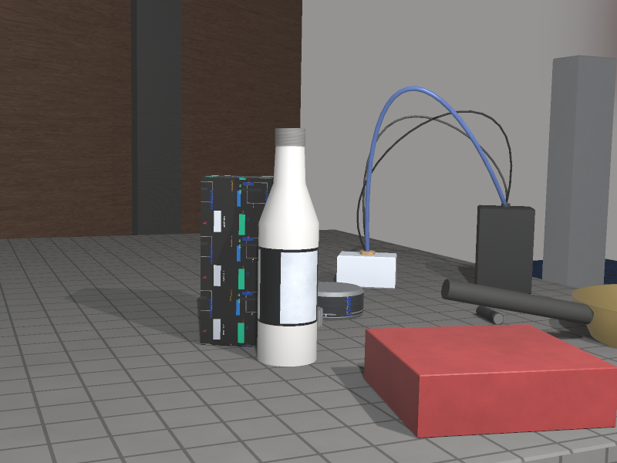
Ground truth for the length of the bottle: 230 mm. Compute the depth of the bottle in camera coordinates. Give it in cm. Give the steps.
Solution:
True size ≈ 23.0 cm (your figure)
Edge pixels: (286, 366), (290, 128)
Apparent size = √((290 − 286)² + (366 − 128)²) = 238 px
Focal length ≈ 810 px
Depth = focal length × true size / apparent size = 810 × 23.0 / 238 = 78.3 cm
